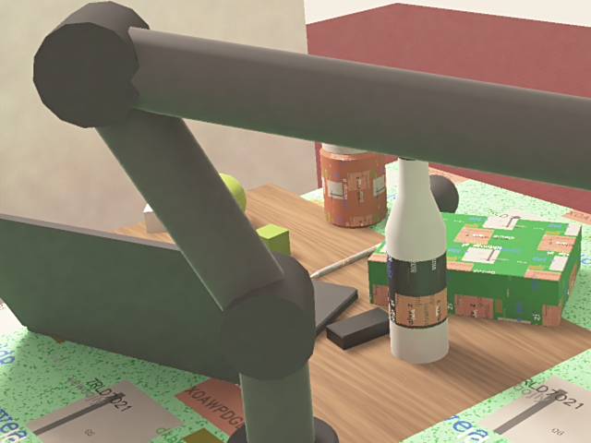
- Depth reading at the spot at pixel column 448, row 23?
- Maybe 643.5 centimeters.
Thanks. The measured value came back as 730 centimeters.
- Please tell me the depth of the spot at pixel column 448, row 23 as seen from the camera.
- 730 centimeters, going by the figure you gave.
